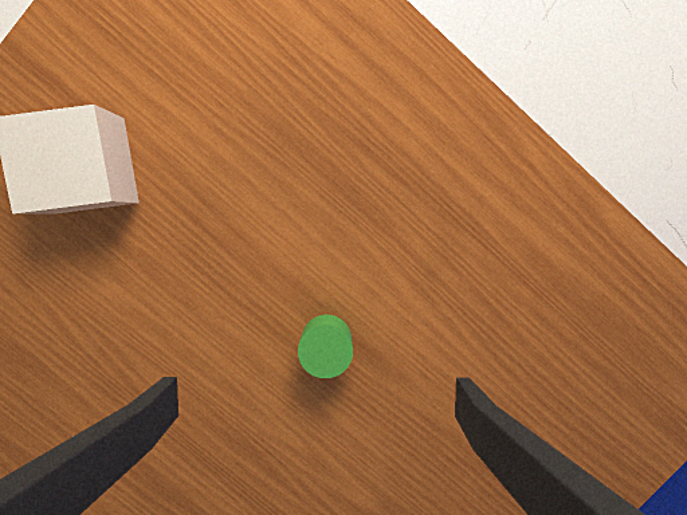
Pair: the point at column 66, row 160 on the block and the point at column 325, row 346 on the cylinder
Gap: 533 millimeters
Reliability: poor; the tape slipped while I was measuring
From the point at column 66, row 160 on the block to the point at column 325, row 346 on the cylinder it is 155 millimeters.
